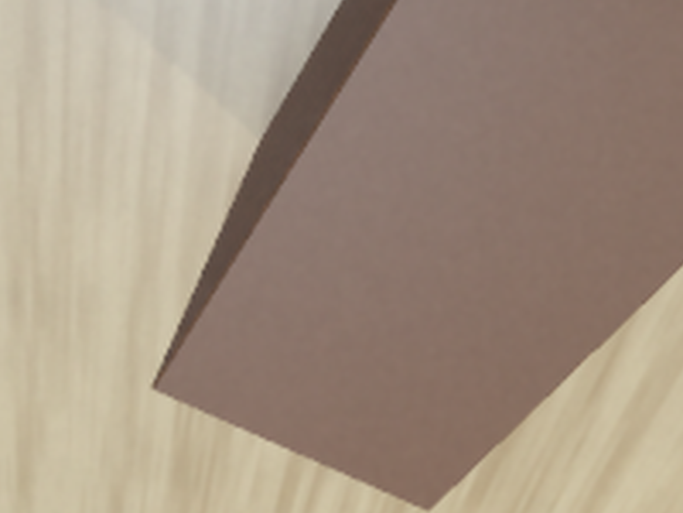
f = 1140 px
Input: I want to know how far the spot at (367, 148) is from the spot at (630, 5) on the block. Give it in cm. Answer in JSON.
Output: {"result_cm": 4.3}
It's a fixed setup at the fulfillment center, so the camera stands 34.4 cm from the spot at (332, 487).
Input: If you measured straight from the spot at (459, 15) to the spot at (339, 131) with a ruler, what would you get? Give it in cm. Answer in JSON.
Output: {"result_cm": 2.6}
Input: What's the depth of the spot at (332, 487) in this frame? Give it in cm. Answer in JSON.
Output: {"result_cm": 34.4}
